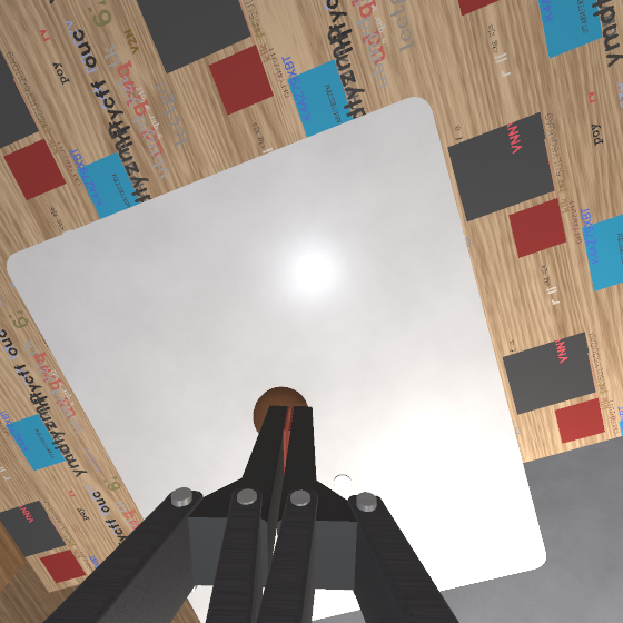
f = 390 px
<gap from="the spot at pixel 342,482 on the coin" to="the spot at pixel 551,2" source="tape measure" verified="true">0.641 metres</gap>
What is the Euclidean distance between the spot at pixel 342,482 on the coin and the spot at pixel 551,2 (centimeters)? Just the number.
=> 64.1
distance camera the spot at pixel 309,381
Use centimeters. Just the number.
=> 54
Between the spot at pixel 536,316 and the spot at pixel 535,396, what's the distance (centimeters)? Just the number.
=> 11.5
